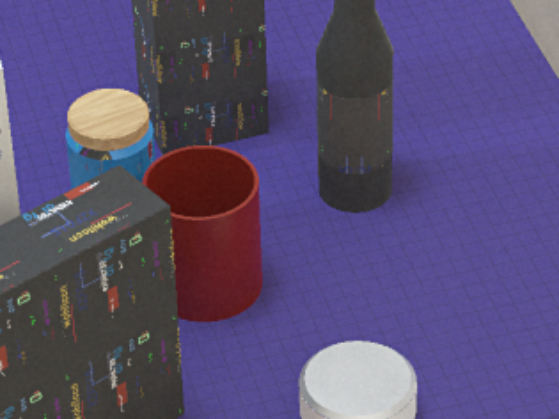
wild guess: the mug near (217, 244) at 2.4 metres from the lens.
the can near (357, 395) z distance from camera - 1.7 metres
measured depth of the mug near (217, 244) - 1.8 metres
